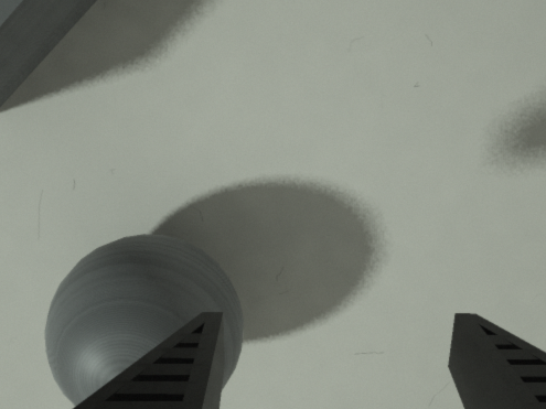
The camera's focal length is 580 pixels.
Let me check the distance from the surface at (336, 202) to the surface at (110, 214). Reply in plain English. As the crow flies, the surface at (336, 202) to the surface at (110, 214) is 2.9 inches.
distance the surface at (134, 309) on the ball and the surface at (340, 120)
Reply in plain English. The segment joining the surface at (134, 309) on the ball and the surface at (340, 120) has a length of 3.3 inches.
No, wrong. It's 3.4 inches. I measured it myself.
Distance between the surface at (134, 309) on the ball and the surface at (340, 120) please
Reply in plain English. Straight-line distance, the surface at (134, 309) on the ball to the surface at (340, 120): 3.4 inches.
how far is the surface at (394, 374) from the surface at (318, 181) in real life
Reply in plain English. The surface at (318, 181) and the surface at (394, 374) are 3.1 inches apart.
